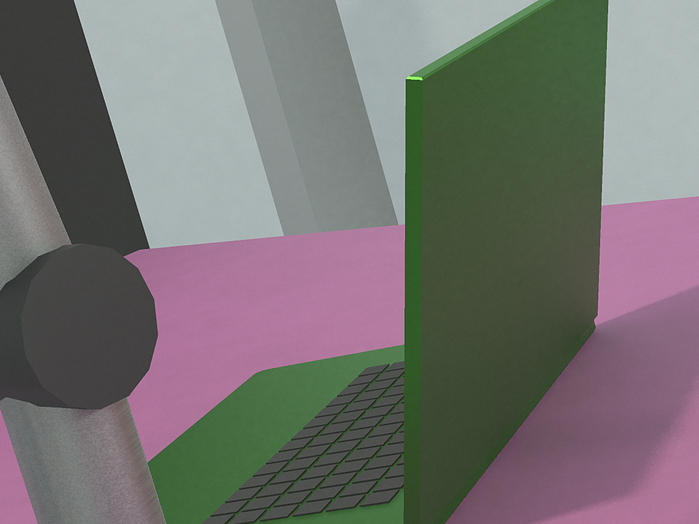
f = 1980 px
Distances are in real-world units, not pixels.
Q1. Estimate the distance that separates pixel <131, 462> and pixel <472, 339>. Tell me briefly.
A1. roughly 0.197 meters

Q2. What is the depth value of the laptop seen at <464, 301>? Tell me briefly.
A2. It's about 0.961 meters away.

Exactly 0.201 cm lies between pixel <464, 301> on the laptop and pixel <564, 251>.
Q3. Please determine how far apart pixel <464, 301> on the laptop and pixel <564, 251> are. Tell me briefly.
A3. 0.201 cm can't be right. It looks like about 0.201 meters.

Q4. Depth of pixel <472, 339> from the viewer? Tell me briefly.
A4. About 0.981 meters.

